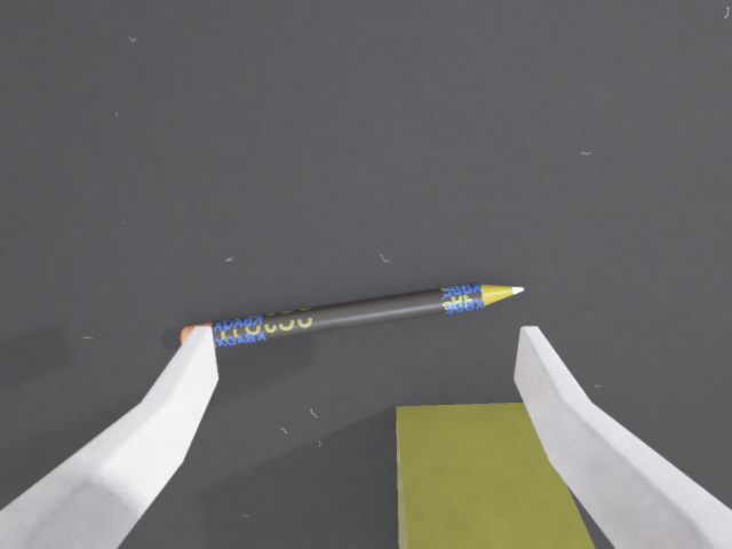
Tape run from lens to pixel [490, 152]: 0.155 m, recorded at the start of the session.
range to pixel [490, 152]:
0.155 m
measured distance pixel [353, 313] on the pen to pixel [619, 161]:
0.091 m
